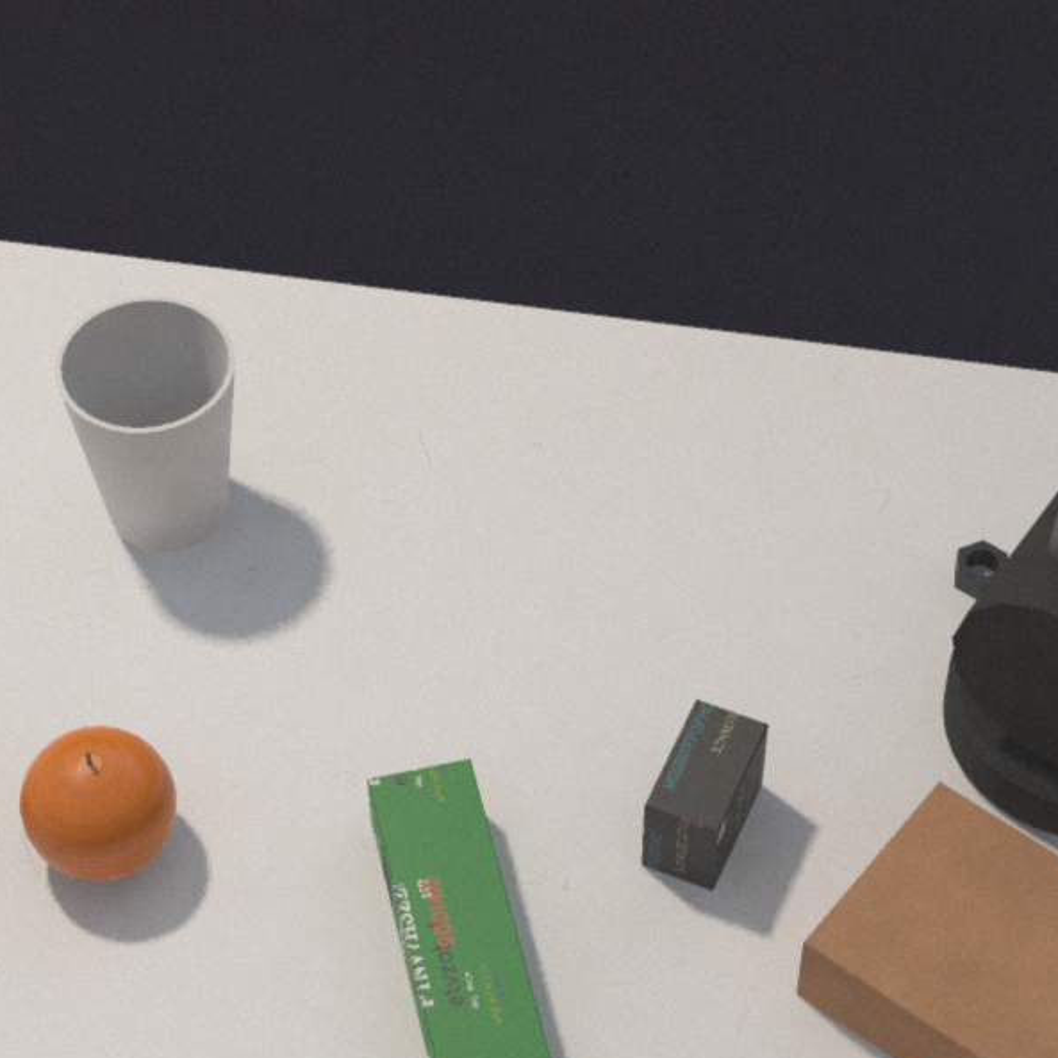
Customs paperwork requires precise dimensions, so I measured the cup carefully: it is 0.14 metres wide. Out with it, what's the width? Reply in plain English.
0.14 metres
